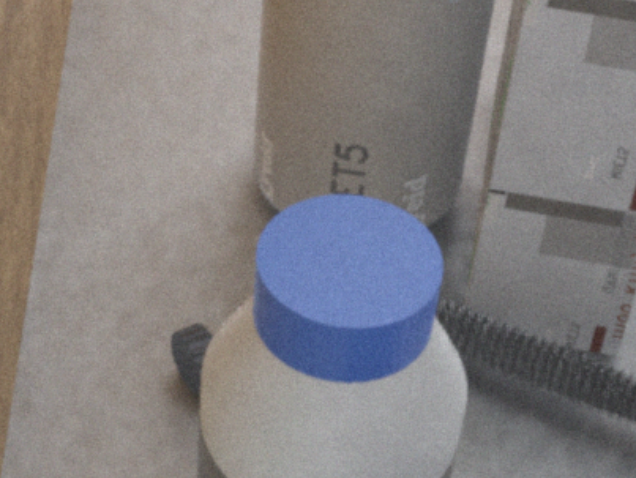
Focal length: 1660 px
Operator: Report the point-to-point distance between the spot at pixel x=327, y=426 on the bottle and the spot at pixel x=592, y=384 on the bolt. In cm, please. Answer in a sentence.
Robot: In the real scene, the spot at pixel x=327, y=426 on the bottle and the spot at pixel x=592, y=384 on the bolt are separated by 11.3 cm, point to point.
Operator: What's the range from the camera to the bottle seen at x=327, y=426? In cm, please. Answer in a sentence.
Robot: The distance between the lens and the bottle seen at x=327, y=426 is 26.6 cm.
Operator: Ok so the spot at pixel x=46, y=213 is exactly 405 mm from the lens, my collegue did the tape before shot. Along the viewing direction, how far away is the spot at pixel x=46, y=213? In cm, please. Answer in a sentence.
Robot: In camera coordinates, the spot at pixel x=46, y=213 has a depth of 40.5 cm.
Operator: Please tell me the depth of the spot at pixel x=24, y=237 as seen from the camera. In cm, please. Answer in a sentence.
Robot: Measured from the camera, the spot at pixel x=24, y=237 is 37.3 cm away.
